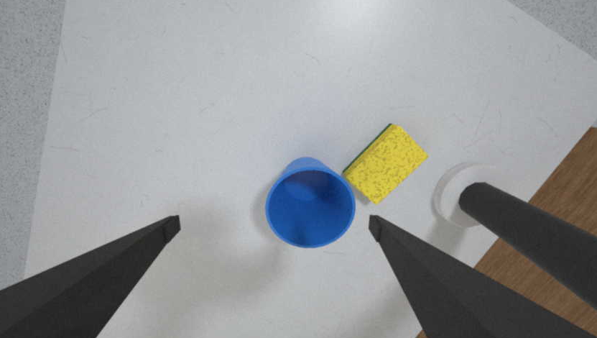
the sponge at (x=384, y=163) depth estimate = 0.28 metres
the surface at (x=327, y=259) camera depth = 0.36 metres
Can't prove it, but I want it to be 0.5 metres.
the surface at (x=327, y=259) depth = 0.36 metres
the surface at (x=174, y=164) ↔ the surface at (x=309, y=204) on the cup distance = 0.18 metres
